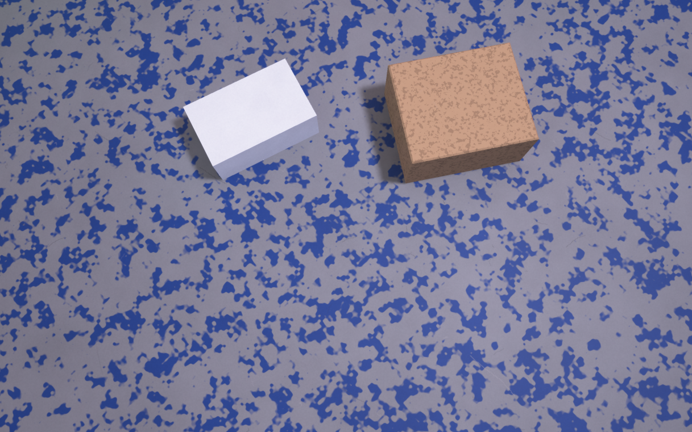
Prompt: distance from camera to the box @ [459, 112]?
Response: 11.4 inches

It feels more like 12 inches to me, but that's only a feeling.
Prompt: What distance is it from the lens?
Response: 11.4 inches

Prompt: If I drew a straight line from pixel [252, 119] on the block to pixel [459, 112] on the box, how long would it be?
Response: 4.2 inches

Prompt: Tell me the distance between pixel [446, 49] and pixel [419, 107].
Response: 2.7 inches

